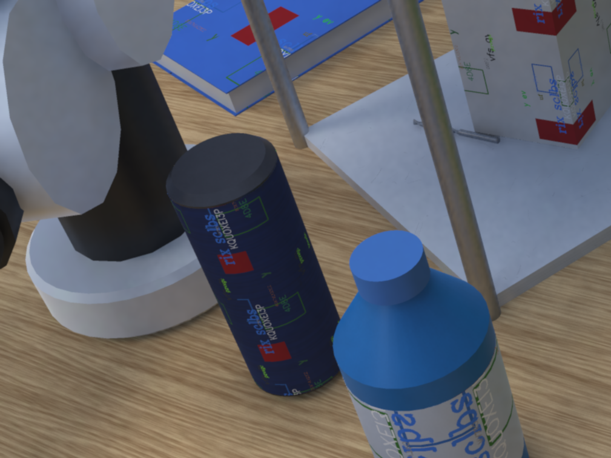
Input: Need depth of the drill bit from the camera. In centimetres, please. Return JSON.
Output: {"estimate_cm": 76.2}
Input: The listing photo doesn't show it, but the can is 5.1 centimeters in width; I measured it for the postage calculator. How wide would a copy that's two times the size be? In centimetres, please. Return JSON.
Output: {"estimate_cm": 10.2}
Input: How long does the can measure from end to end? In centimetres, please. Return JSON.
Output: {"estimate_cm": 13.7}
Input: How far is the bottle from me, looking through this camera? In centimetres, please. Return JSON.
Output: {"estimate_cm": 49.5}
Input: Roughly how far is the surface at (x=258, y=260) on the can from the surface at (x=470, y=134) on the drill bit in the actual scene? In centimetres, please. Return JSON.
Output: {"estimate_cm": 21.8}
